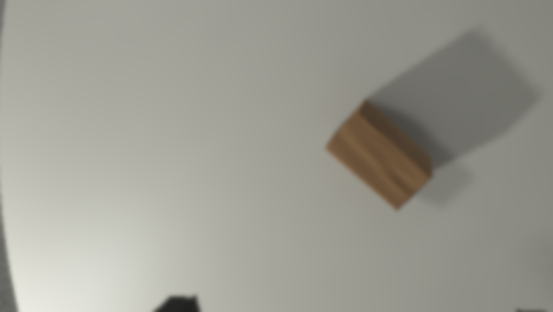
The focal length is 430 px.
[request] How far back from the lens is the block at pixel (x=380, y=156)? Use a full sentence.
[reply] The camera sees the block at pixel (x=380, y=156) at a depth of 7.4 inches.
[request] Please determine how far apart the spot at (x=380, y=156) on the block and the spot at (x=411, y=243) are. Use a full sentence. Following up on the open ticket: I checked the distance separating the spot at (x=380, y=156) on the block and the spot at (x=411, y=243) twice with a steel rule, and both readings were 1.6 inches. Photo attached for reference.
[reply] The distance from the spot at (x=380, y=156) on the block to the spot at (x=411, y=243) is 1.6 inches.
